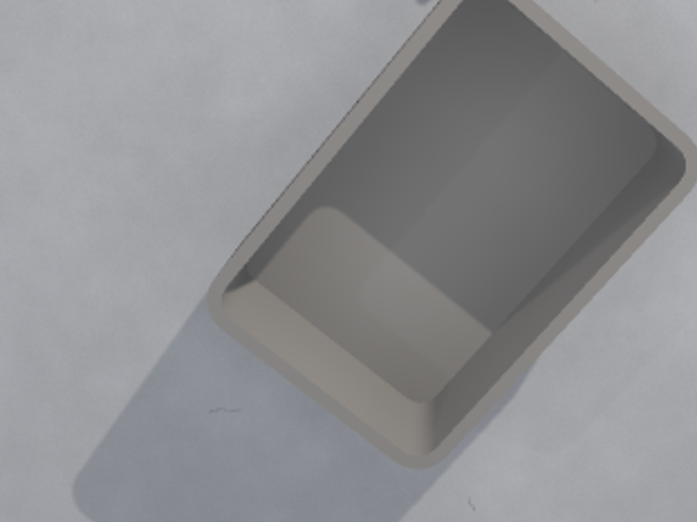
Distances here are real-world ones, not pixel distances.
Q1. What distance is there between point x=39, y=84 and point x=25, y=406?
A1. 0.115 metres

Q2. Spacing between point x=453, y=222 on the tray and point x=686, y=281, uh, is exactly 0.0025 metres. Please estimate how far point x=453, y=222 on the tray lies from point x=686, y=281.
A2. About 0.083 metres, going by the photo. Is 0.0025 metres a typo?

